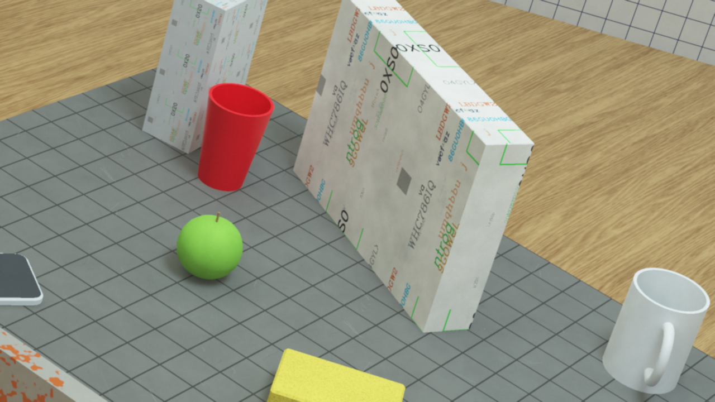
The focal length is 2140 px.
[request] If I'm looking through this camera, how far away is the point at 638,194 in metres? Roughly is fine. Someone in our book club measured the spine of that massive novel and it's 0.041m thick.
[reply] roughly 3.9m
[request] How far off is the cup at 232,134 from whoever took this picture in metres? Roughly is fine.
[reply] roughly 2.1m
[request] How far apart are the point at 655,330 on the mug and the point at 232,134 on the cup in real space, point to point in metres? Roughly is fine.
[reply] roughly 0.5m
